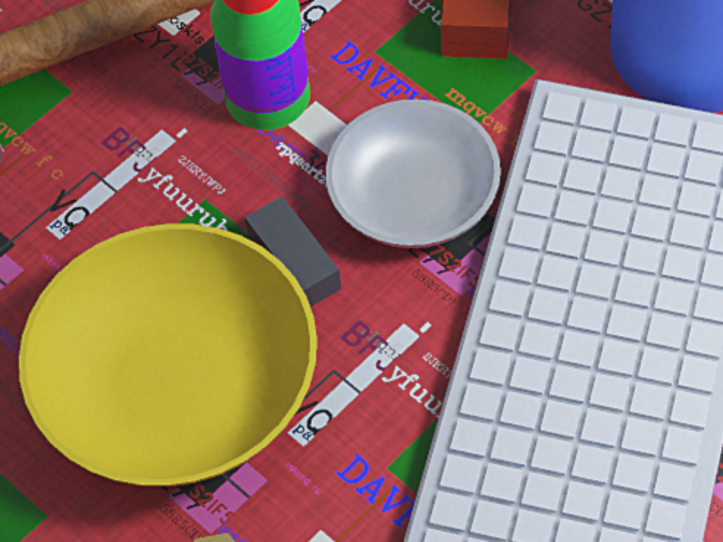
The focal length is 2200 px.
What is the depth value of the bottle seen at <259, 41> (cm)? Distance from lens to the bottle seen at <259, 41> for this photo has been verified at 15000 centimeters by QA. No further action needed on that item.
It looks closer to 106.3 centimeters, so I'd double-check that 15000 centimeters.
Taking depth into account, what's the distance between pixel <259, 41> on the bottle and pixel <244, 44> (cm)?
0.7 centimeters.
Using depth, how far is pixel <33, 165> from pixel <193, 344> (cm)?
13.9 centimeters.
